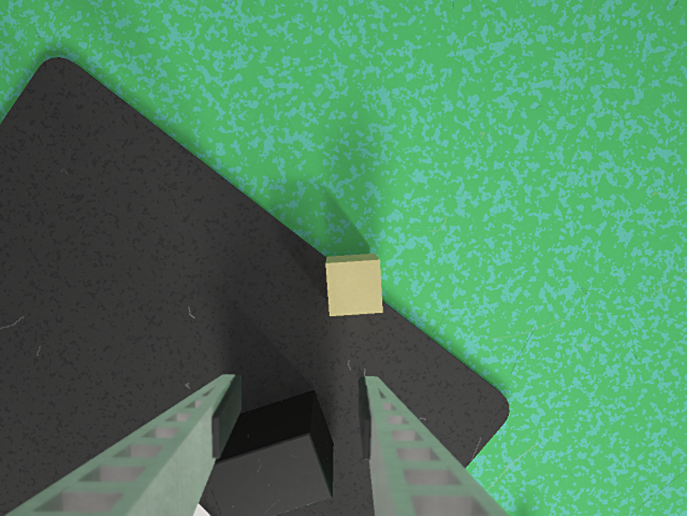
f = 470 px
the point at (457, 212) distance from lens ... 196 mm
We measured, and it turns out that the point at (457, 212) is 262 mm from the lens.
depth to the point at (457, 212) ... 262 mm
